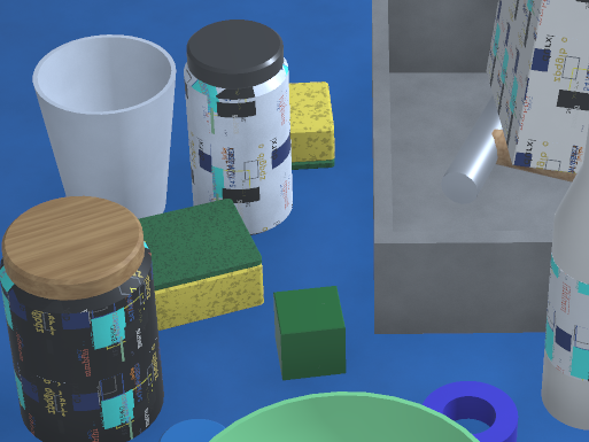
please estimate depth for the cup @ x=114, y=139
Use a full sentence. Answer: The range from the camera to the cup @ x=114, y=139 is 48.1 inches.
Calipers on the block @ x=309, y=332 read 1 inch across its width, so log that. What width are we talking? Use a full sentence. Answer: The width across the block @ x=309, y=332 works out to 1 inch.
